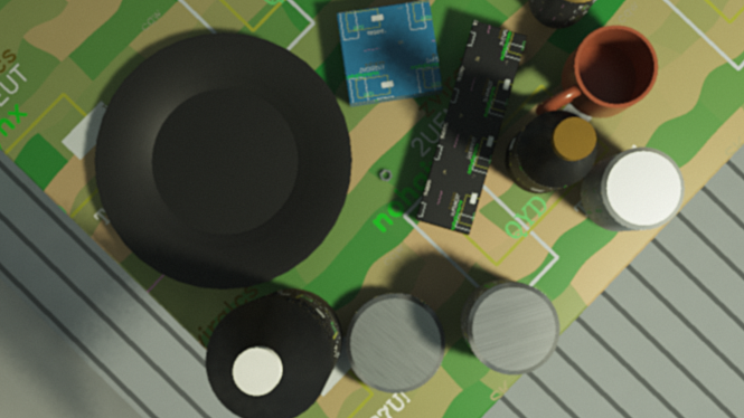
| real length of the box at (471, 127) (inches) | 7 |
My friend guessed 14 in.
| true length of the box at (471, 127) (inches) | 7 |
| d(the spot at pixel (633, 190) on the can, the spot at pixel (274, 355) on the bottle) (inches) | 13.6 |
